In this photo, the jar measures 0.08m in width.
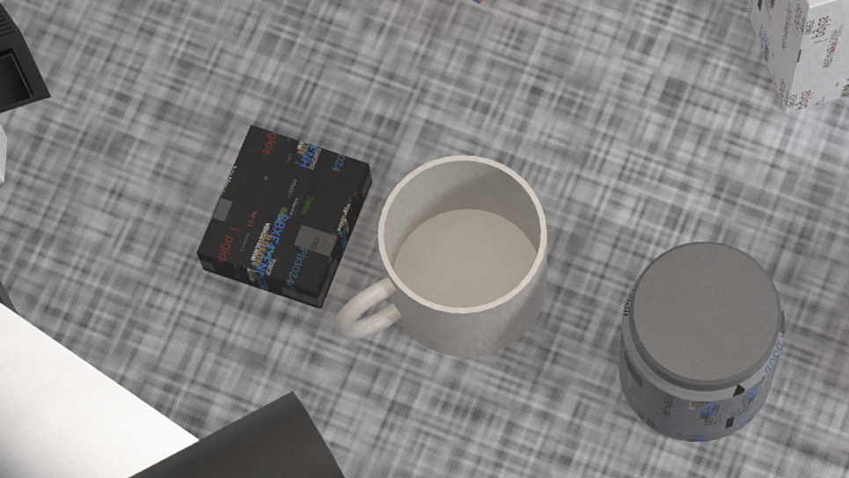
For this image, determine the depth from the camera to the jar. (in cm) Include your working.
Actual size = 8.0 cm, as given
Opposite edges: (621, 328), (779, 354)
Size in the image = sqrt((779 - 621)^2 + (354 - 328)^2) = 160 px
Focal length: about 2450 px
Depth = focal length * actual size / size in the image = 2450 * 8.0 / 160 = 122.5 cm
